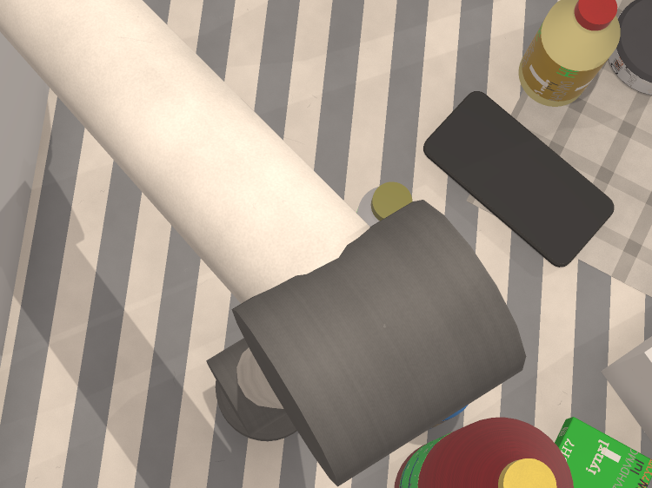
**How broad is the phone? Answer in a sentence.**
Width-wise, the phone comes in at 7.7 centimetres.

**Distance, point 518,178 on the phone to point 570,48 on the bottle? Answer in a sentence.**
Going straight from point 518,178 on the phone to point 570,48 on the bottle covers 13.5 centimetres.

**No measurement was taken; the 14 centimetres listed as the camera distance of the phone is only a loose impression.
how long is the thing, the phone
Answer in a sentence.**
The overall length of the phone works out to 15.8 centimetres.

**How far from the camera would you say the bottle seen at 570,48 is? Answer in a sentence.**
The camera sees the bottle seen at 570,48 at a depth of 98.5 centimetres.

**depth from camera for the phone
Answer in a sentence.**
The depth of the phone is 106.6 centimetres.

